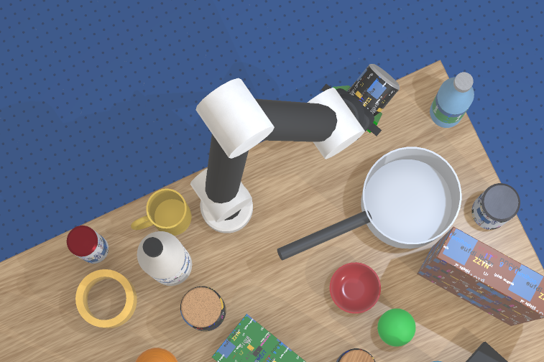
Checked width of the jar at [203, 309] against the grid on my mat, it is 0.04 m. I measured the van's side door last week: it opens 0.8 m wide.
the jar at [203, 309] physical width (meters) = 0.04
